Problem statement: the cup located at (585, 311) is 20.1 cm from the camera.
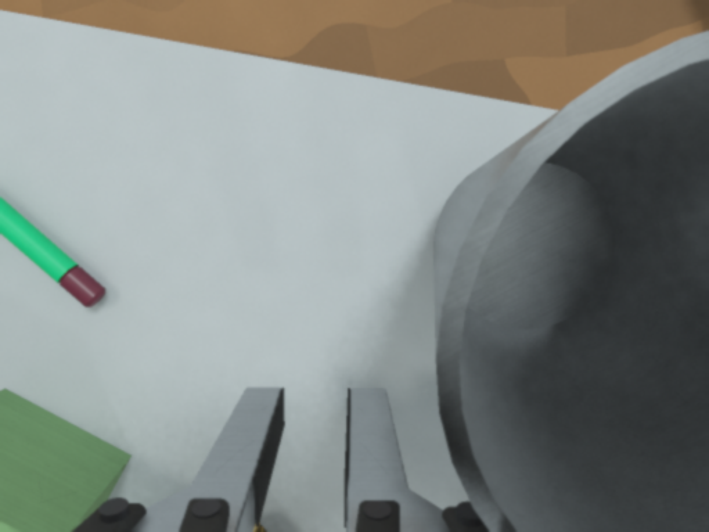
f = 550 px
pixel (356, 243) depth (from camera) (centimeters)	20.6
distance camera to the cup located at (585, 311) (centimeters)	20.1
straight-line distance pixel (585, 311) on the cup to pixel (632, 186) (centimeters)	5
